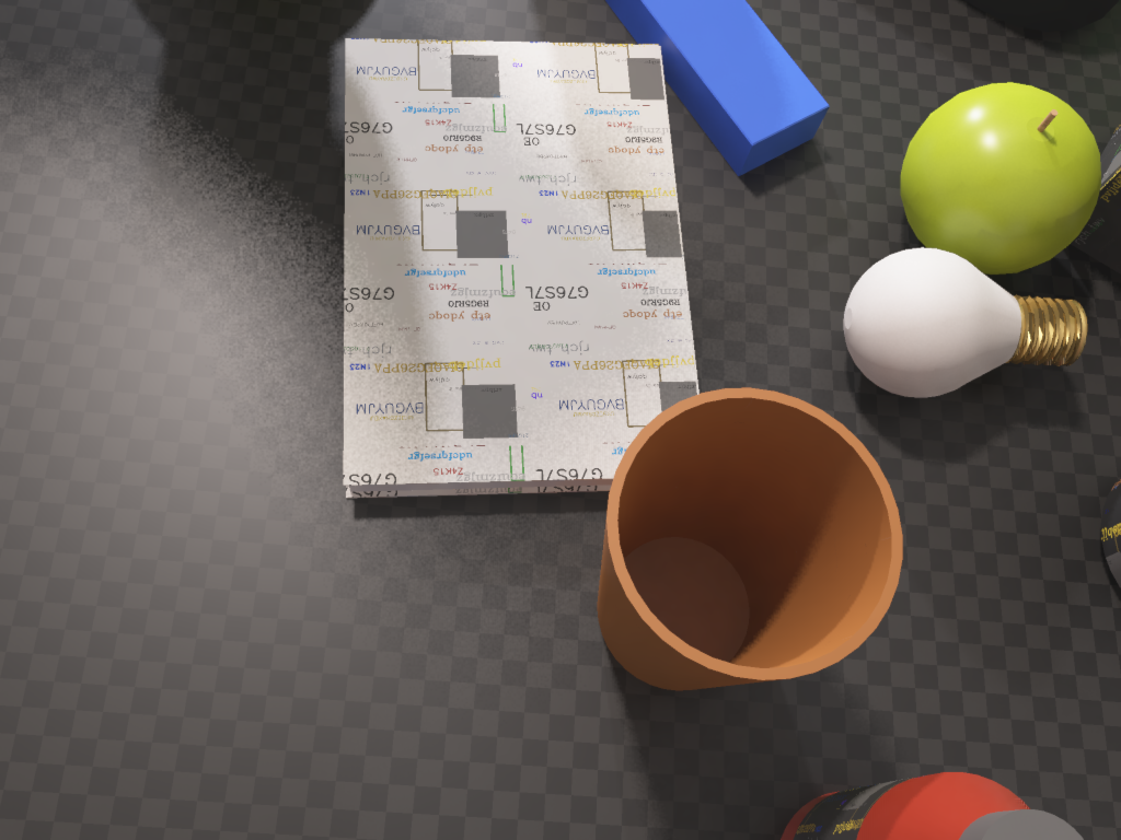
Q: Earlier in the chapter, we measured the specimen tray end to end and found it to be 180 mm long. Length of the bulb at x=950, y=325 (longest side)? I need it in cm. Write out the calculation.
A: Depth ≈ 43.1 cm
Endpoints: (845, 340), (1037, 296)
Span in the image = √((1037 - 845)² + (340 - 296)²) = 197 px
Focal length ≈ 1160 px
Actual span = depth × span in the image / focal length = 43.1 × 197 / 1160 = 7.3 cm
